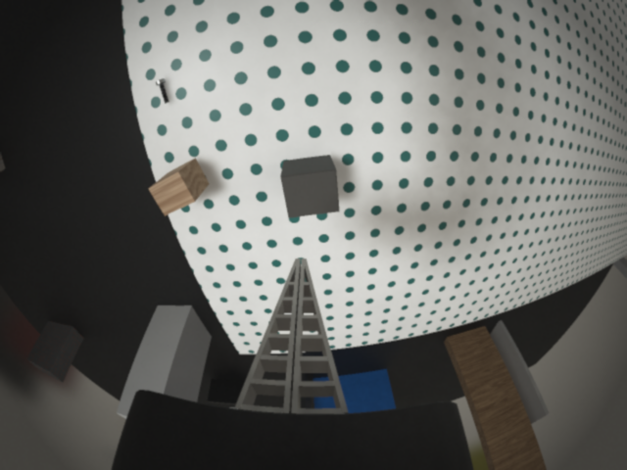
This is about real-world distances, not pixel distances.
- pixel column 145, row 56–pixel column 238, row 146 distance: 16.6 cm
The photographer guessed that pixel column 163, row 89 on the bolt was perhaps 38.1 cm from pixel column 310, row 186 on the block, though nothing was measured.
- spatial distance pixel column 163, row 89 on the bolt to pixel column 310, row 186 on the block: 20 cm
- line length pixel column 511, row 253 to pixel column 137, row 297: 191.6 cm
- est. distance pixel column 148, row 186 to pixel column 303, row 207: 105.6 cm
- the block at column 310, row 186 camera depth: 23.5 cm
